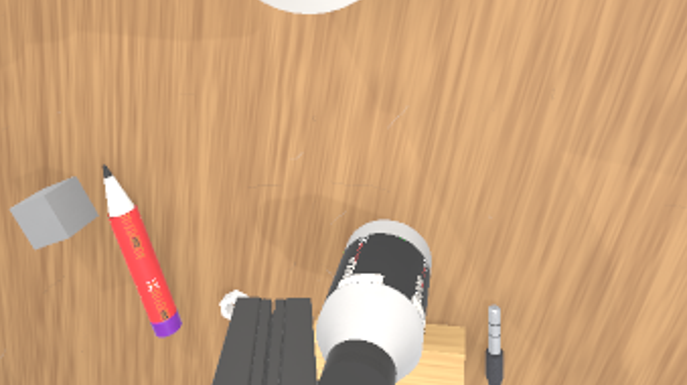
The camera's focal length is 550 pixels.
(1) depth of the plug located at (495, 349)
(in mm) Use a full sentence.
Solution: In camera coordinates, the plug located at (495, 349) has a depth of 317 millimetres.
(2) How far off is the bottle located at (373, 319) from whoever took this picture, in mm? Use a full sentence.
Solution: The bottle located at (373, 319) has a depth from the camera of 237 millimetres.
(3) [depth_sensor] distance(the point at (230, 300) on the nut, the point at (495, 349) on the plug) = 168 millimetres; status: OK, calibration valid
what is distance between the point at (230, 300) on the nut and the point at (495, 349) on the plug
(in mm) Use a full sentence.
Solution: From the point at (230, 300) on the nut to the point at (495, 349) on the plug it is 168 millimetres.
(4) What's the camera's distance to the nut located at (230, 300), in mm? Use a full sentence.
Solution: The scene depth at the nut located at (230, 300) is 366 millimetres.
